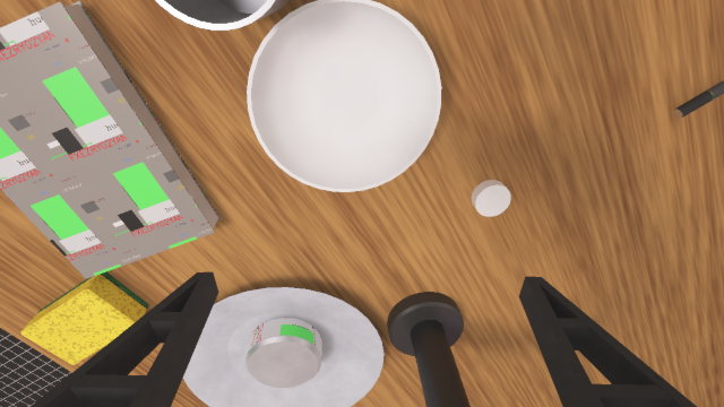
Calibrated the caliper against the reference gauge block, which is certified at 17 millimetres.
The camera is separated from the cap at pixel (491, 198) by 380 millimetres.
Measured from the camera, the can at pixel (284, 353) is 421 millimetres away.
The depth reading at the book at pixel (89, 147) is 309 millimetres.
